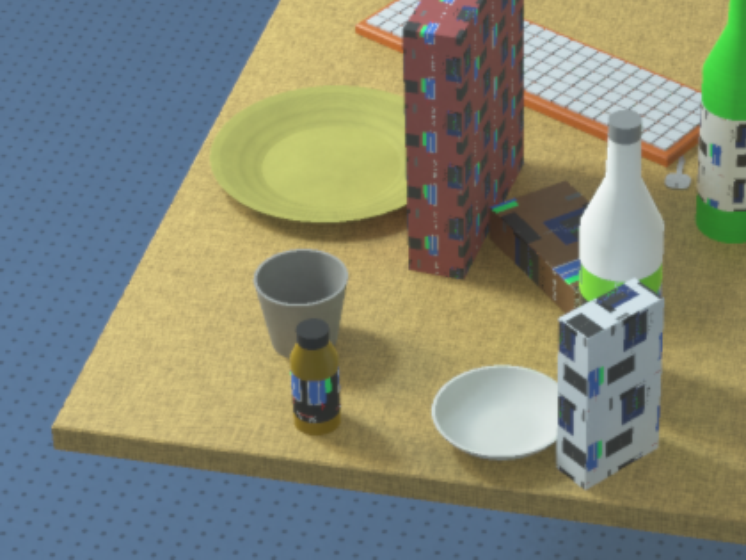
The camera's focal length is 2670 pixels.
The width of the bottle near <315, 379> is 0.04m.
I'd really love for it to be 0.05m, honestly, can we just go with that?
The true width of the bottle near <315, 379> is 0.04m.
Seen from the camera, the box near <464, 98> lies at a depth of 2.55m.
